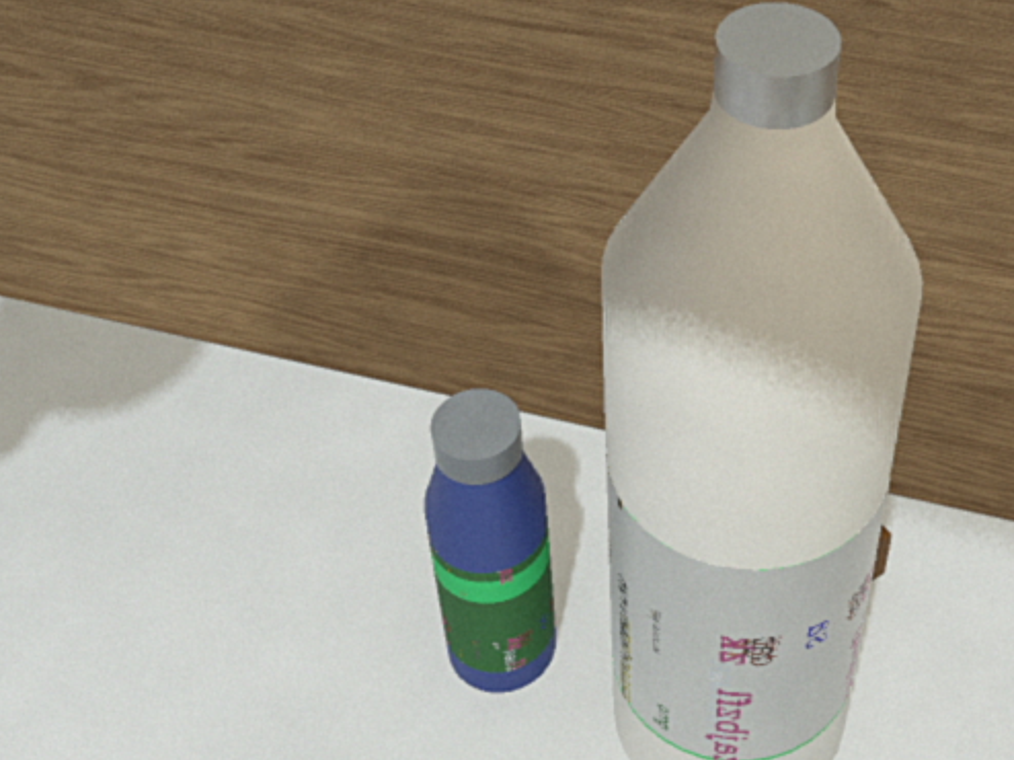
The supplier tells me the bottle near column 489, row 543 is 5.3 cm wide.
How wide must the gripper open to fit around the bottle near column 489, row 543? The true width of the bottle near column 489, row 543 is 5.3 cm.
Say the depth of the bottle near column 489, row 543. The z-distance from the camera to the bottle near column 489, row 543 is 65 cm.
